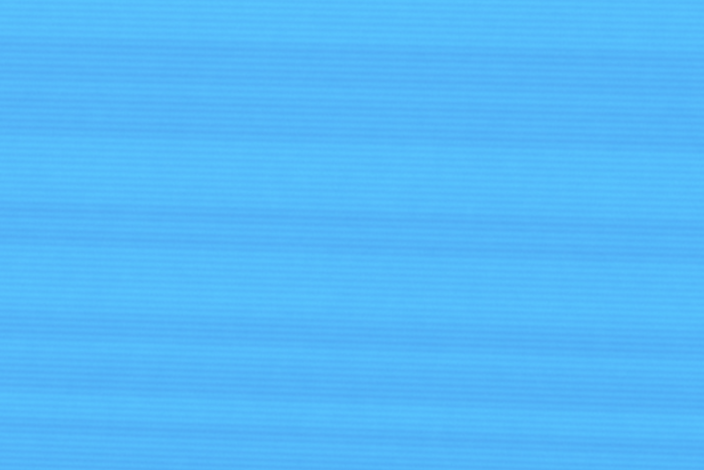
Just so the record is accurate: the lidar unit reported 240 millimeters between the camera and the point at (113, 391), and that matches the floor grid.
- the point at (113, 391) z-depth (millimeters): 240
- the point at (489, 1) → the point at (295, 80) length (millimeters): 21
